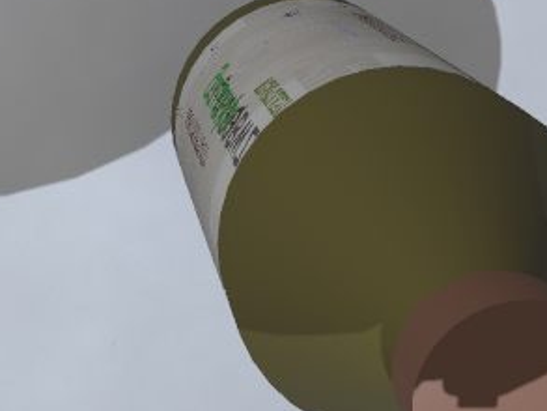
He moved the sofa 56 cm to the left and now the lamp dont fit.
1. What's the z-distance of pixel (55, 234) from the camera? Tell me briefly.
I'd say 39.2 cm.
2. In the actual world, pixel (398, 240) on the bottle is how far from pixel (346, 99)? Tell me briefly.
The distance is about 3.6 cm.
